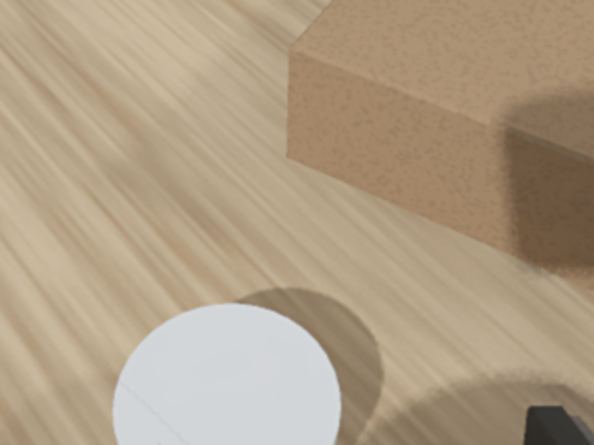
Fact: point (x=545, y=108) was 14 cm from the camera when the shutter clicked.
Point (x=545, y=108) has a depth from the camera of 14 cm.
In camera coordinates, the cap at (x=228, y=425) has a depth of 11.5 cm.
